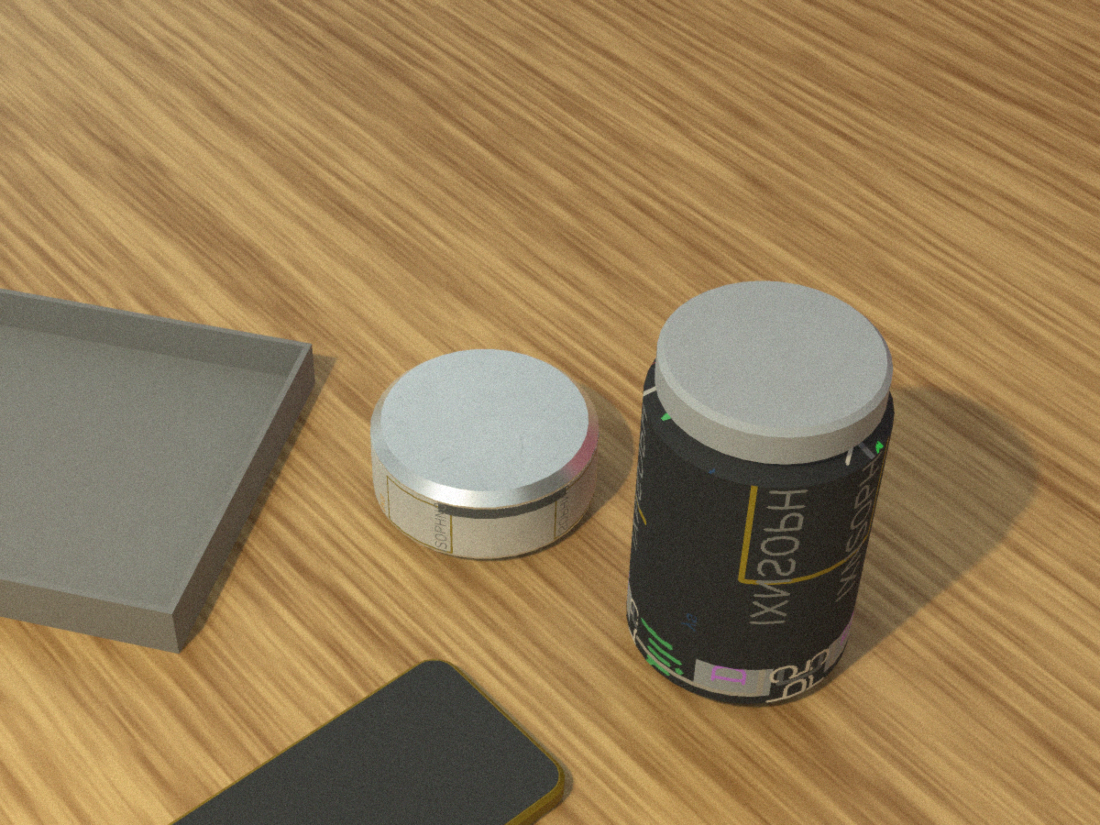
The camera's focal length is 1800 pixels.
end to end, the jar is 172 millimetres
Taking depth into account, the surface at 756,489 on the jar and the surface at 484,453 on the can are 172 millimetres apart.
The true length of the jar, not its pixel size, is 172 millimetres.
